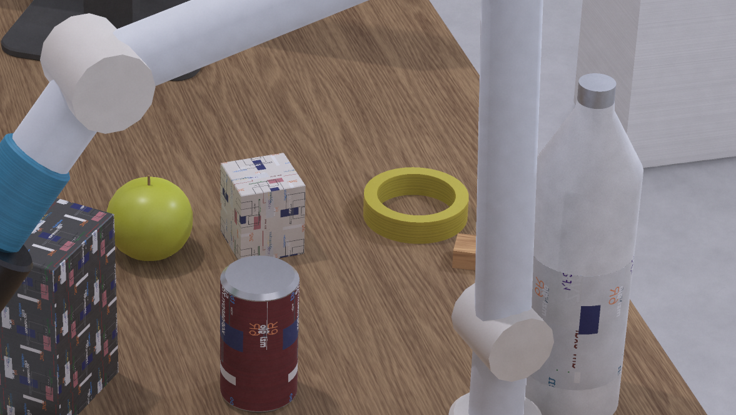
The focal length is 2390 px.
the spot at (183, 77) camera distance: 2.52 metres
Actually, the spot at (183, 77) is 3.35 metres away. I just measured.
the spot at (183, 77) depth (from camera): 3.35 metres
